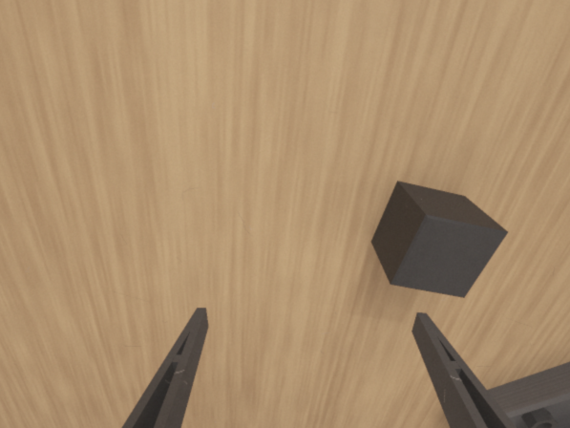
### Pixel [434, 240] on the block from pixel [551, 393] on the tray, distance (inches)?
6.5 inches.

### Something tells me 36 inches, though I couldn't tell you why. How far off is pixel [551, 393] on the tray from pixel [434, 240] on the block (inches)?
6.5 inches.

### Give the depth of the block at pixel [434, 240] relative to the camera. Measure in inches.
4.5 inches.

